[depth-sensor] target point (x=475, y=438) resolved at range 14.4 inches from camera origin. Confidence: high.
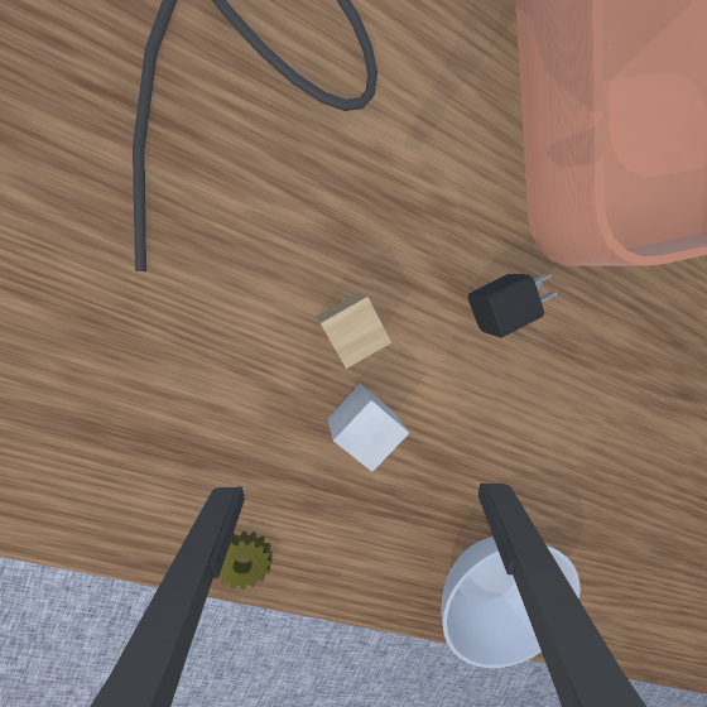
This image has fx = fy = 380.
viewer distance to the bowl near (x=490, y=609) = 15.9 inches.
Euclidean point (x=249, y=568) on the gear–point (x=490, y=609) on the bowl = 10.3 inches.
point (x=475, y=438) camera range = 14.4 inches.
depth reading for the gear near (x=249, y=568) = 13.6 inches.
